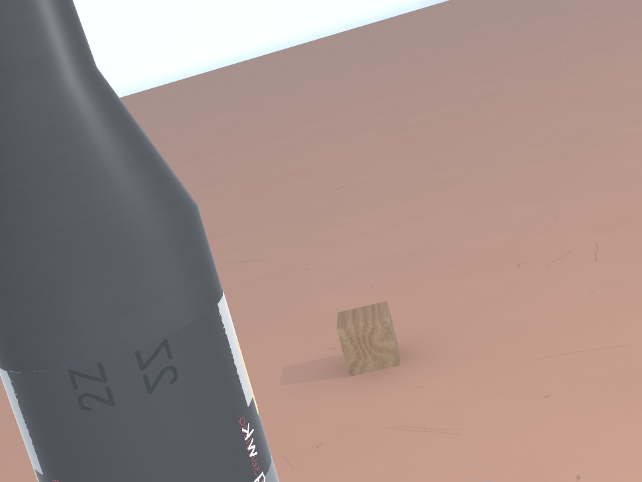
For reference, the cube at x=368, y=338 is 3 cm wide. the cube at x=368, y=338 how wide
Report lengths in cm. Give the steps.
Actual size ≈ 3.0 cm, as given
Answer: 3.0 cm
